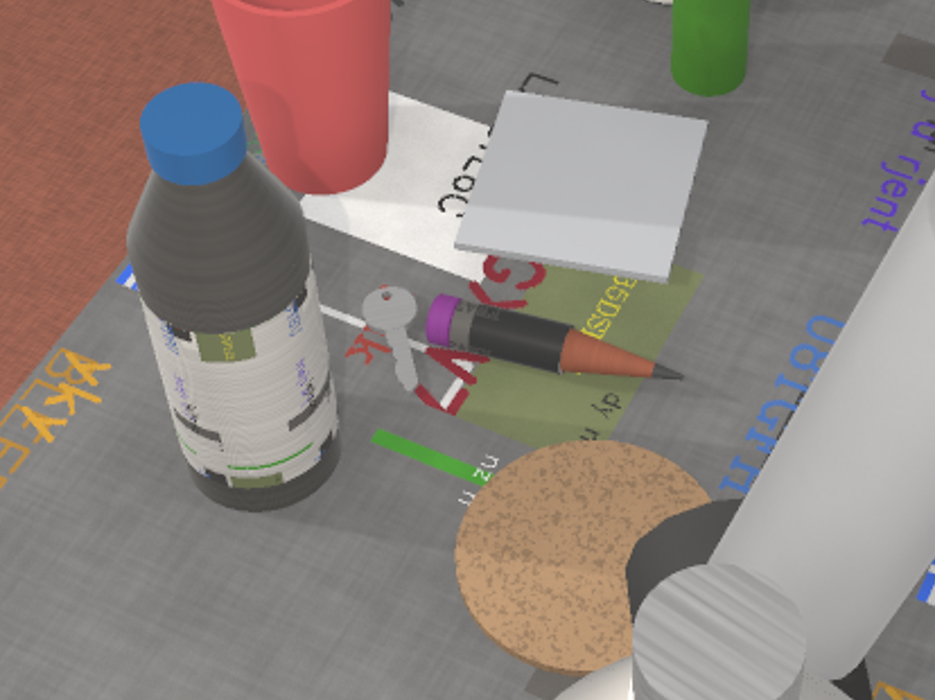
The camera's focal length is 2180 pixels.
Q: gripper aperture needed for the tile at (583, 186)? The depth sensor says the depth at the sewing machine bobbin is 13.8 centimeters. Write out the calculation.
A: Depth ≈ 85.3 cm
Endpoints: (480, 168), (687, 202)
Apparent size = sqrt((687 - 480)^2 + (202 - 168)^2) = 210 px
Physical size = depth * apparent size / focal length = 85.3 * 210 / 2180 = 8.2 cm
